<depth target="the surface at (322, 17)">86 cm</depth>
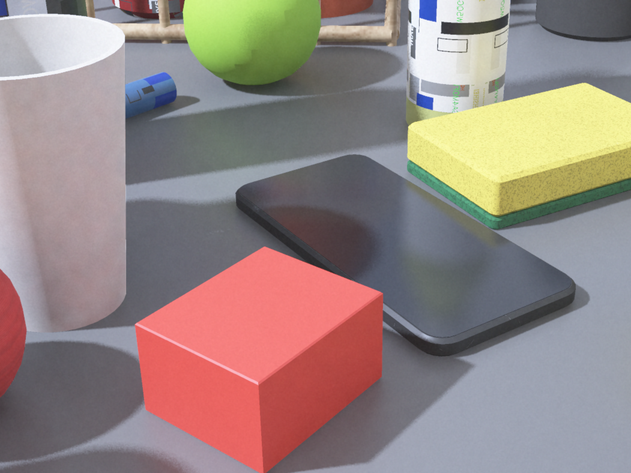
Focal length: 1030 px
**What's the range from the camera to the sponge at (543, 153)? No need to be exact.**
54 cm

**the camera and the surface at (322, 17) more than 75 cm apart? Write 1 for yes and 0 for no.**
1

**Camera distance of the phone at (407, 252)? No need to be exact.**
50 cm

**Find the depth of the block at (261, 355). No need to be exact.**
37 cm

